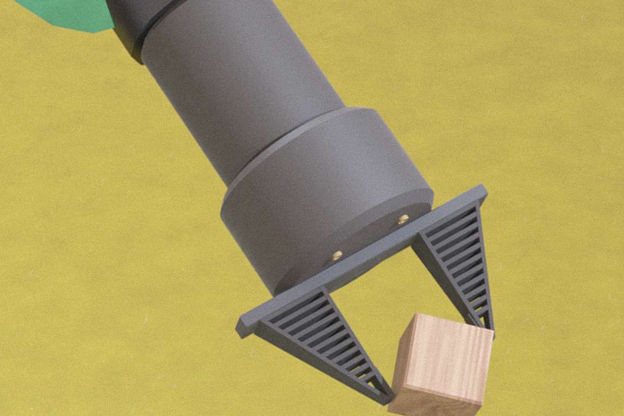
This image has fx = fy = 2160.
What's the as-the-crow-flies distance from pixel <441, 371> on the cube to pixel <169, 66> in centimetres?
17.5 cm
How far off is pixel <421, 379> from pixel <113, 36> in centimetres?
282.6 cm
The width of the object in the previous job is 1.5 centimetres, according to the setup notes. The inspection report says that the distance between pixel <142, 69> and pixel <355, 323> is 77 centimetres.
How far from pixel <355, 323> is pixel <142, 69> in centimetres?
77 cm
